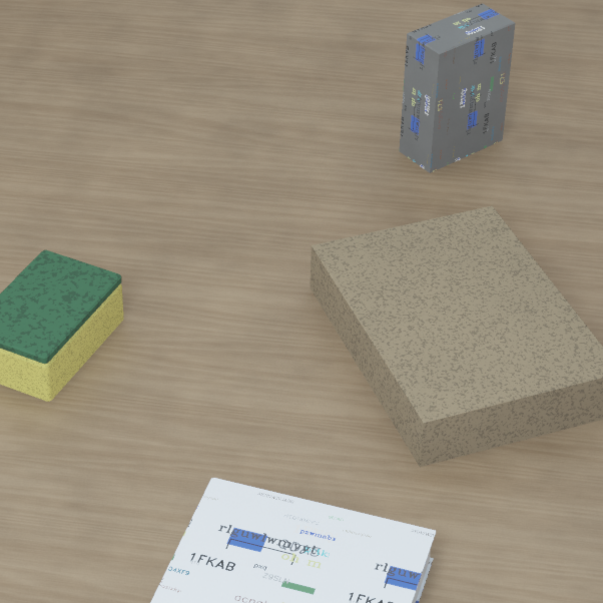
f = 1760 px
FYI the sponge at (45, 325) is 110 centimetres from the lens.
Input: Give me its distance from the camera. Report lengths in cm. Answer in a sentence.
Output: The camera is 110 centimetres from the sponge at (45, 325).
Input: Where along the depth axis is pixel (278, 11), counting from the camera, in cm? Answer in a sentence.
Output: The depth is 148.3 centimetres.
